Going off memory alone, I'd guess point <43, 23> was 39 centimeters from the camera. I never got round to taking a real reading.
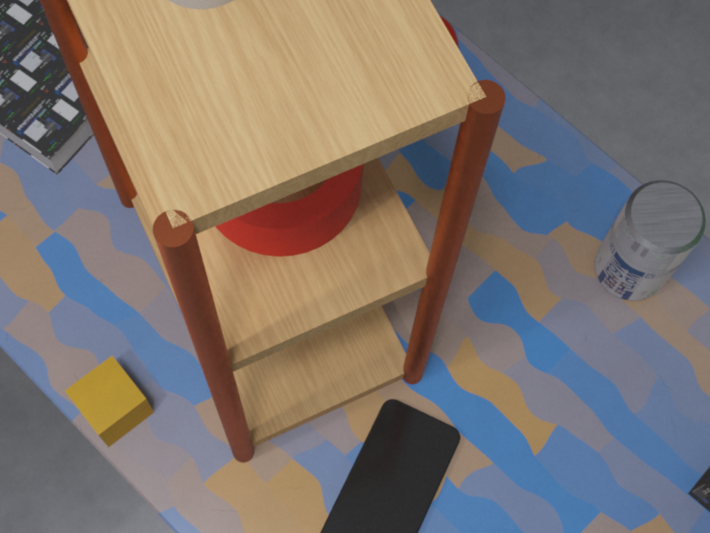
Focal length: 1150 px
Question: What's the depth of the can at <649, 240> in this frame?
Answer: ~93.1 centimeters

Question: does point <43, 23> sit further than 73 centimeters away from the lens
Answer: Yep

